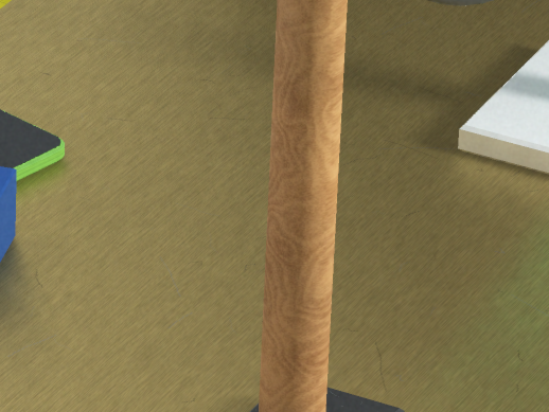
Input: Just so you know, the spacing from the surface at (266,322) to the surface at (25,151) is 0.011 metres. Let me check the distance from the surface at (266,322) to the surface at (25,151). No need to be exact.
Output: That 0.011 metres doesn't fit this picture. I'd estimate 0.3 metres.
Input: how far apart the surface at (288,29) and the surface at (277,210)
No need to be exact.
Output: 0.1 metres
